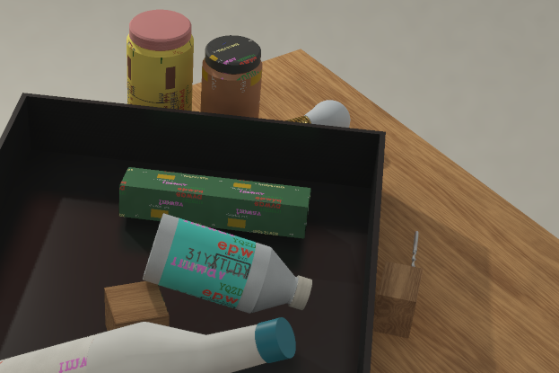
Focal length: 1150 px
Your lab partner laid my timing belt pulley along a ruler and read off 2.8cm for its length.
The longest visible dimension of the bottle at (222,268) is 15cm.
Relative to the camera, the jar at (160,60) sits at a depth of 128cm.
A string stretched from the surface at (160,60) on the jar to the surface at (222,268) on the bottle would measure 34cm.
